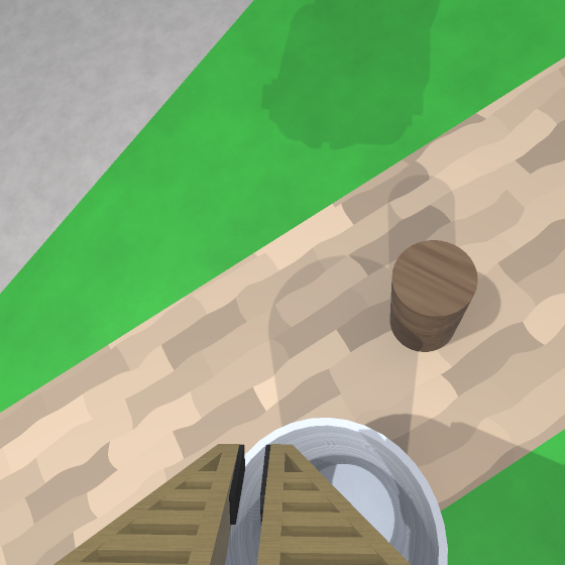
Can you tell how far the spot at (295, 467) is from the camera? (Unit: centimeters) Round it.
The spot at (295, 467) has a depth from the camera of 10 centimetres.
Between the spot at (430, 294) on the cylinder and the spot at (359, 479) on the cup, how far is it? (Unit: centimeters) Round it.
From the spot at (359, 479) on the cup to the spot at (430, 294) on the cylinder it is 12 centimetres.
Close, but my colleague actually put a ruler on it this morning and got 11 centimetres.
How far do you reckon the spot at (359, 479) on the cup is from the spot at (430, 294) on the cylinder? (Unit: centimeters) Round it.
Measured in 3D, the distance from the spot at (359, 479) on the cup to the spot at (430, 294) on the cylinder is 11 centimetres.
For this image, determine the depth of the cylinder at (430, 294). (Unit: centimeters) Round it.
The camera depth at the cylinder at (430, 294) is 22 centimetres.
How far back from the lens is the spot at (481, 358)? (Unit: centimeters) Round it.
In camera coordinates, the spot at (481, 358) has a depth of 27 centimetres.
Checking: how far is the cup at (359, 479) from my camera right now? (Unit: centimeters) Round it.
The cup at (359, 479) is at a depth of 26 centimetres.
